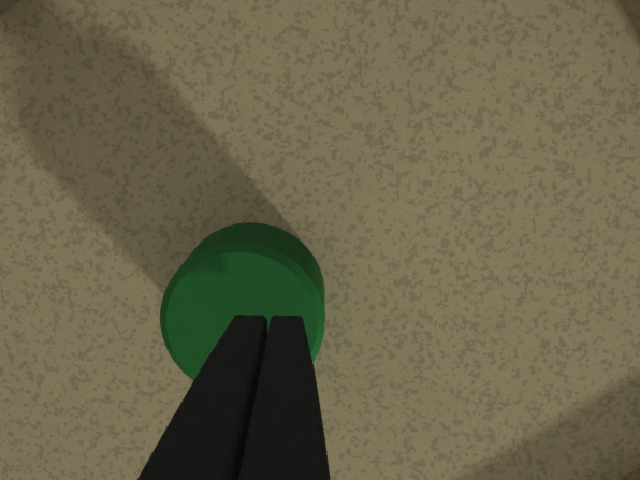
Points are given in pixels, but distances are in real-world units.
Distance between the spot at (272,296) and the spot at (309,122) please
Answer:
around 3.7 cm
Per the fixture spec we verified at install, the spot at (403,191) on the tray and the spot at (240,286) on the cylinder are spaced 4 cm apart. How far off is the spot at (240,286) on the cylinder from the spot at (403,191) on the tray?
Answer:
4 cm
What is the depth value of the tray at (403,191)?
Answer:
around 12.9 cm
